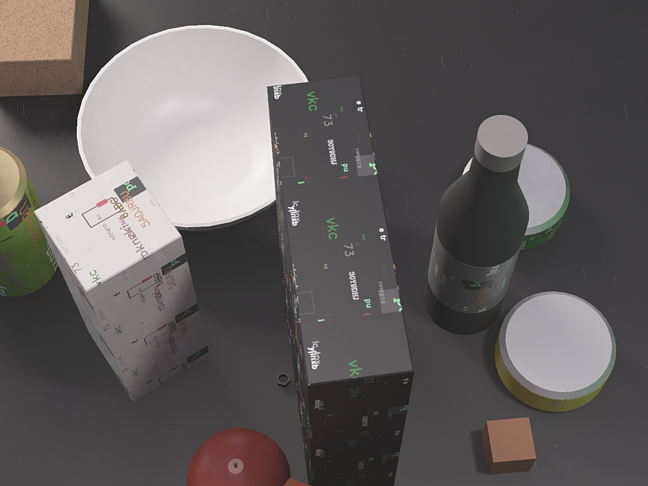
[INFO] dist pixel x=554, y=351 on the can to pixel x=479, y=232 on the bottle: 5.5 inches.
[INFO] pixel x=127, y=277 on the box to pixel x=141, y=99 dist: 11.3 inches.
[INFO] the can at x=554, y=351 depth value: 33.1 inches.
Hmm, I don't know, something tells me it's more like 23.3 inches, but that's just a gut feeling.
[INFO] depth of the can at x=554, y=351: 33.1 inches.
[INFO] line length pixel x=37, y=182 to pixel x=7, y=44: 4.6 inches.
